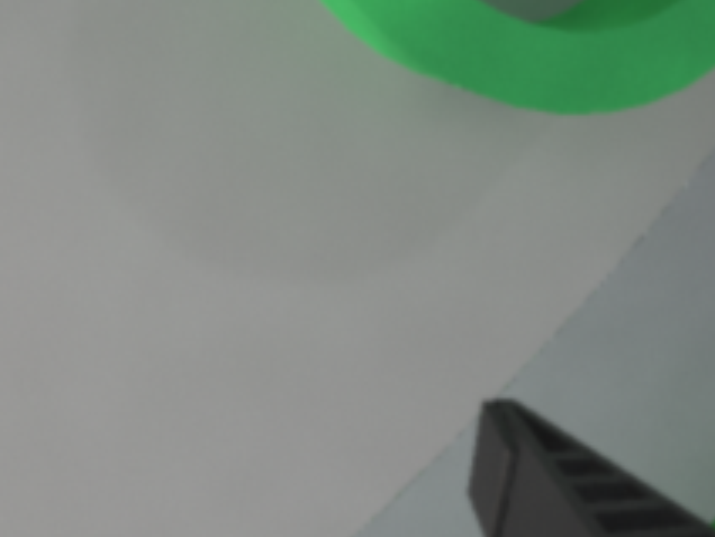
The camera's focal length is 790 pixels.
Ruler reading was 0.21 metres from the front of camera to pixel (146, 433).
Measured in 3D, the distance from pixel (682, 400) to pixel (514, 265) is 1.087 metres.
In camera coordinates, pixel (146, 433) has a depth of 0.21 metres.
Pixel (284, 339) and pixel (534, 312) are 0.068 metres apart.
